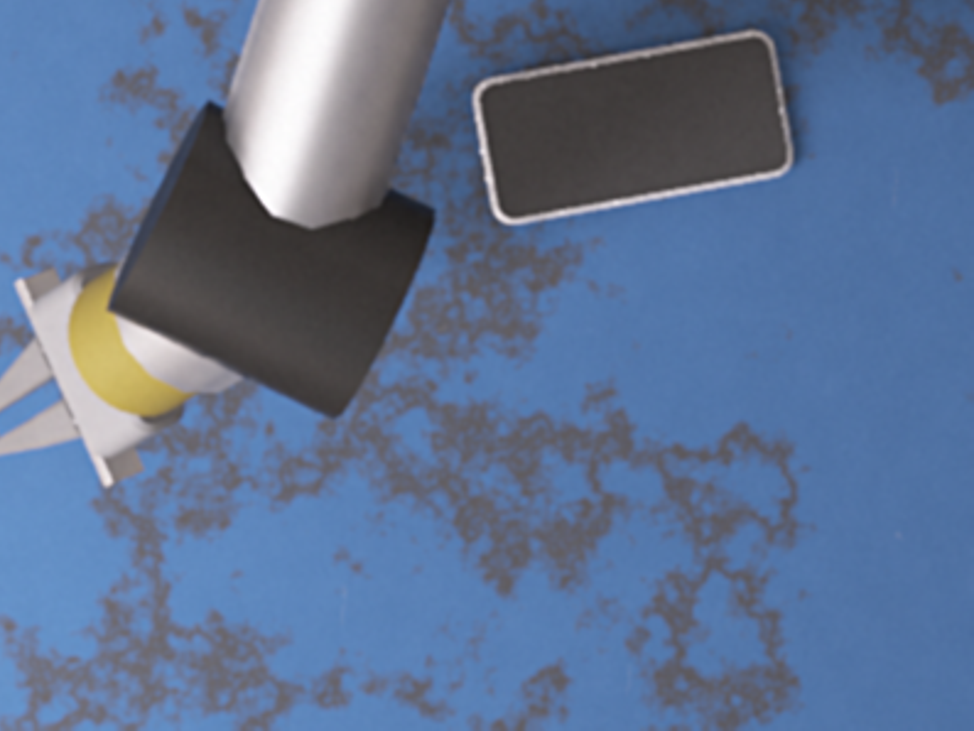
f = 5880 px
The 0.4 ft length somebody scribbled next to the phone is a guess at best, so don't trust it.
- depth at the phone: 9 ft
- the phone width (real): 0.2 ft
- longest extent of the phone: 0.5 ft
